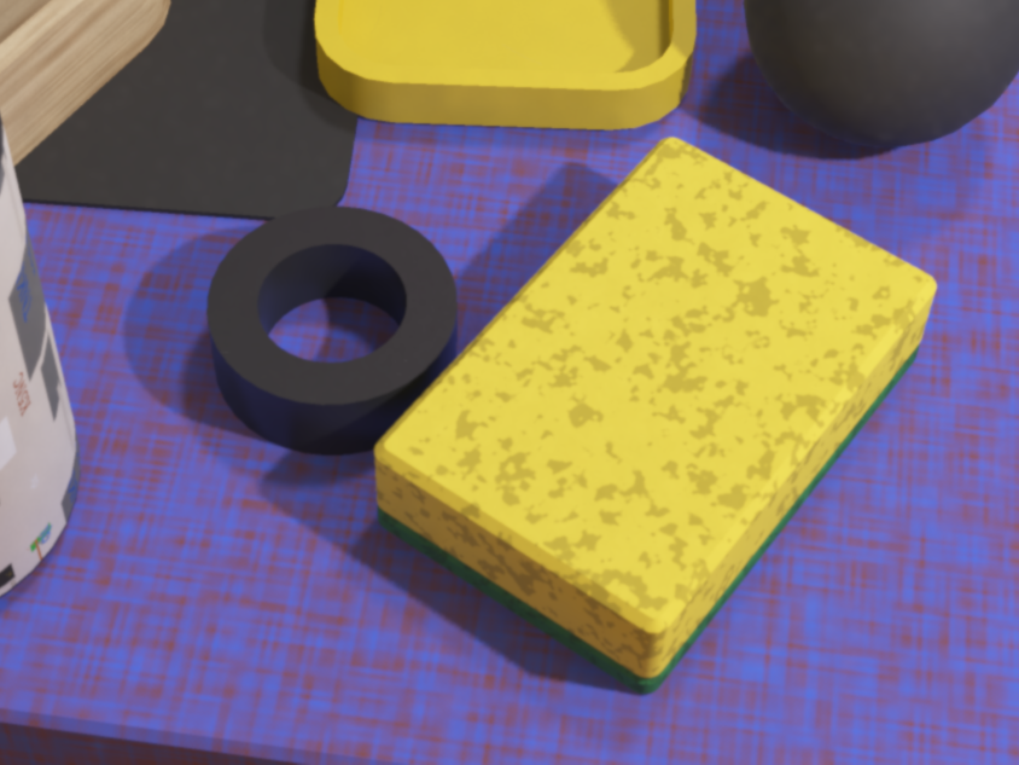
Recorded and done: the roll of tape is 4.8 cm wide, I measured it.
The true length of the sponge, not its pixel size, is 10.1 cm.
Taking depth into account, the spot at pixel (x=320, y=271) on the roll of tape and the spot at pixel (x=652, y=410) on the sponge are 8 cm apart.
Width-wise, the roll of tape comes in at 4.8 cm.
